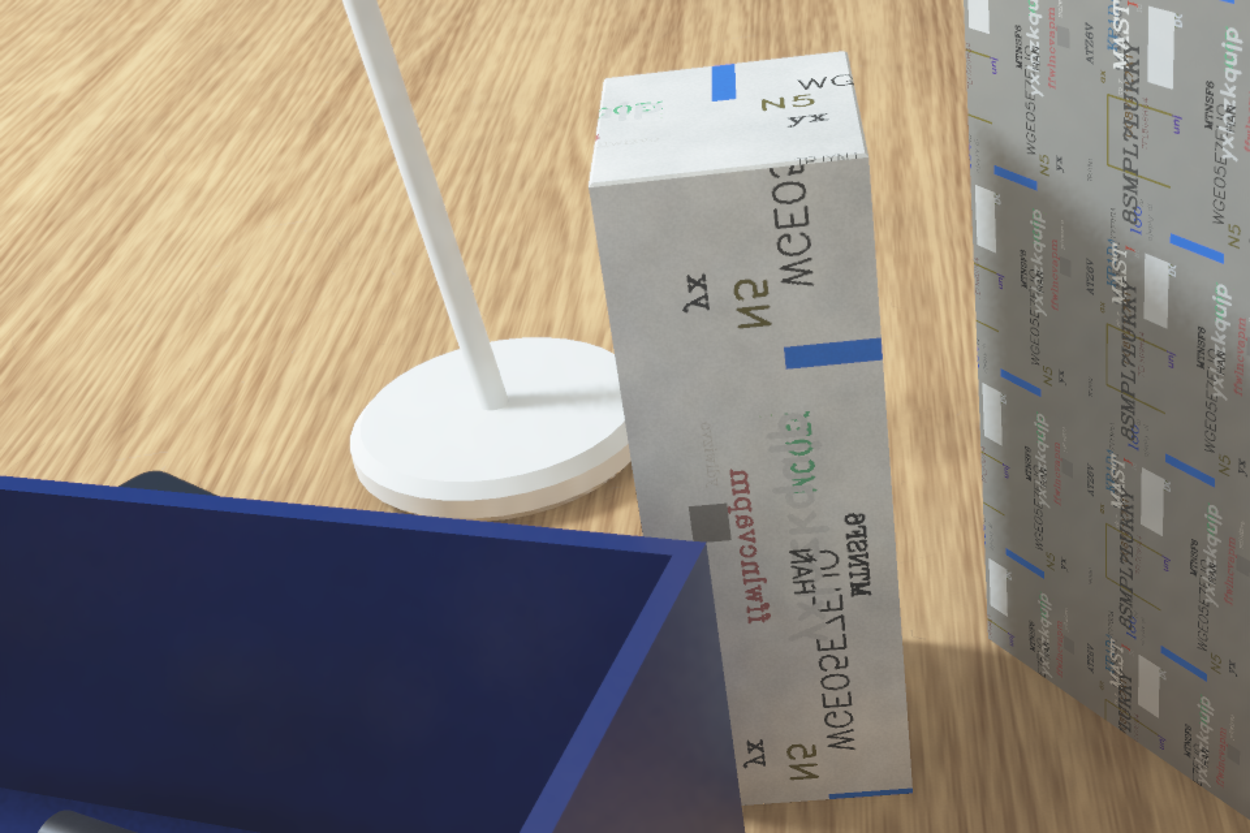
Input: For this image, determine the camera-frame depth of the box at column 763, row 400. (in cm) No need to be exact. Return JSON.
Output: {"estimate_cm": 44}
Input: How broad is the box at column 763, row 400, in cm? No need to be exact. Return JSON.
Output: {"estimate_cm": 7}
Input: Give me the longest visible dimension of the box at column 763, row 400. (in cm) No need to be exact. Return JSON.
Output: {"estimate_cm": 21}
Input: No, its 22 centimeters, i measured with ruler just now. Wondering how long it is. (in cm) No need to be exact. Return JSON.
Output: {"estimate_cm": 22}
